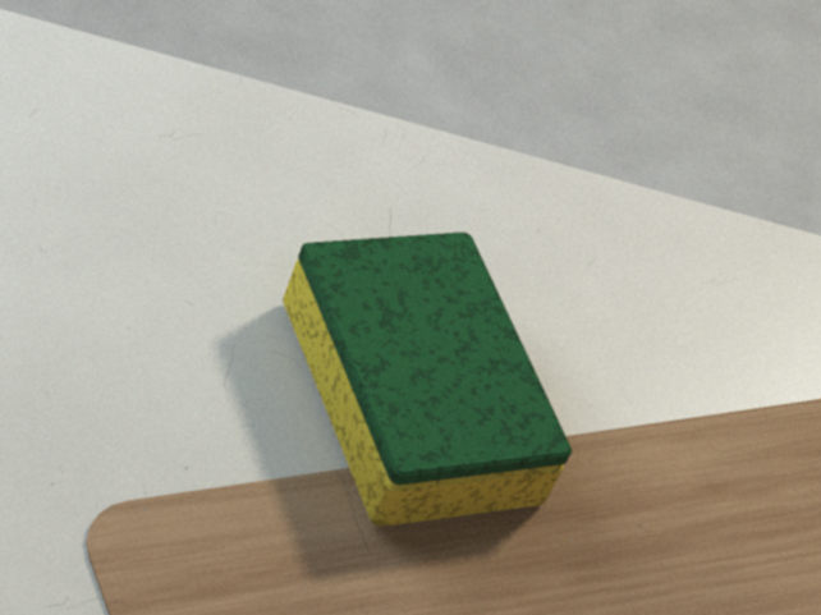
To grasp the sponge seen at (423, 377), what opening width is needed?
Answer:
Maybe 6.1 cm.
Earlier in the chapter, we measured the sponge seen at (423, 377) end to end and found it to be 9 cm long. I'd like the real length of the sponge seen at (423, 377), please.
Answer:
9 cm.
